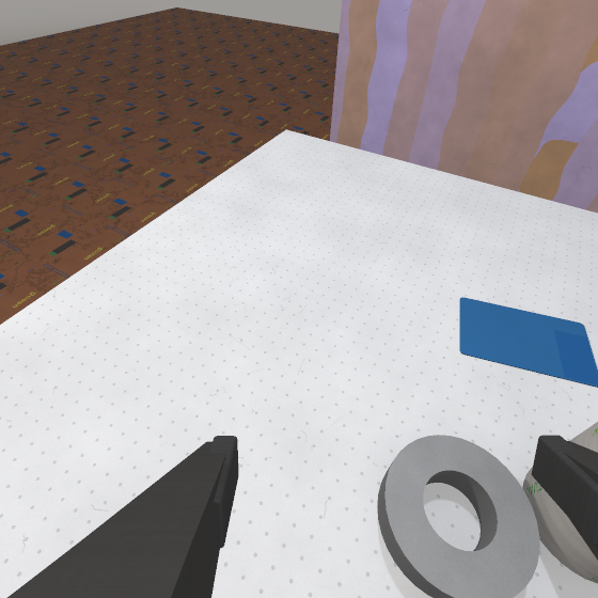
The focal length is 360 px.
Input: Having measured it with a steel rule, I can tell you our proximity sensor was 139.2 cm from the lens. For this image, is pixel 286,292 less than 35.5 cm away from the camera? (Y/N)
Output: Y
